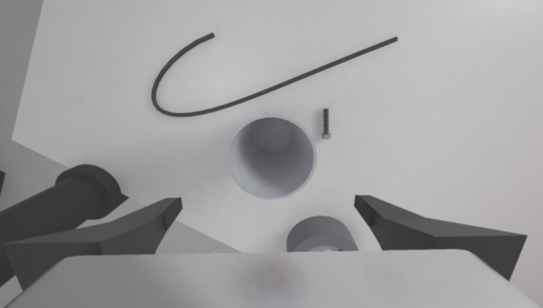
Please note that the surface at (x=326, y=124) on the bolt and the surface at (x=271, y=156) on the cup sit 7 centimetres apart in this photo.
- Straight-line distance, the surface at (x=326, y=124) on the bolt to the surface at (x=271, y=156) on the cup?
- 7 centimetres
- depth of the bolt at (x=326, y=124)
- approximately 24.2 centimetres
